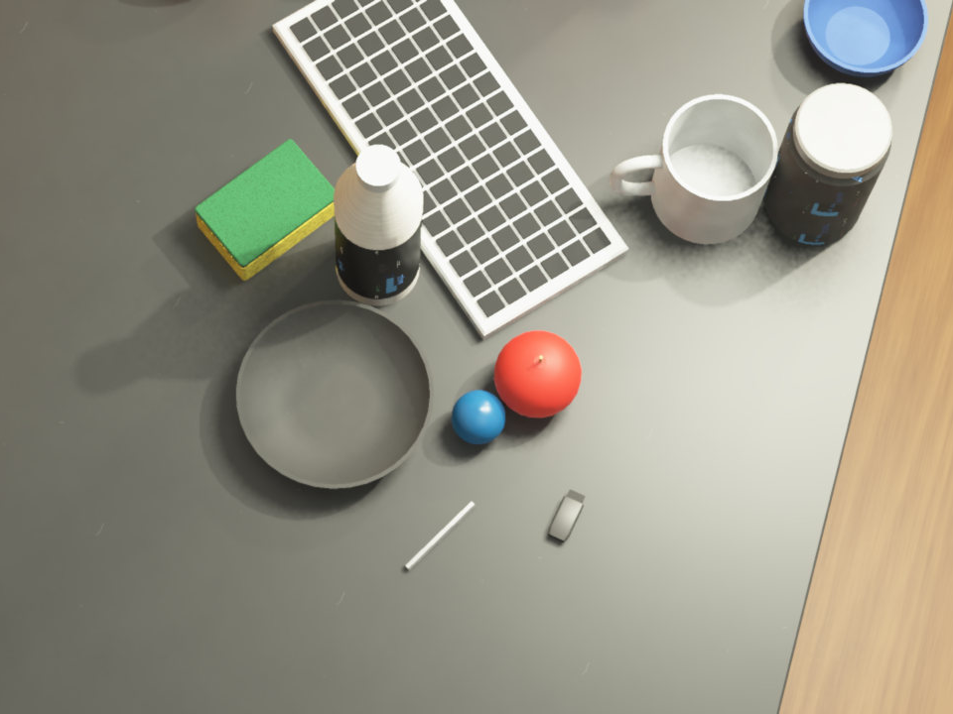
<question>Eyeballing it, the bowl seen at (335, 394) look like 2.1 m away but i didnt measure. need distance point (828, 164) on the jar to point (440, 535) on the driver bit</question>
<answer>0.39 m</answer>
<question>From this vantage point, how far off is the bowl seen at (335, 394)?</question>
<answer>1.93 m</answer>
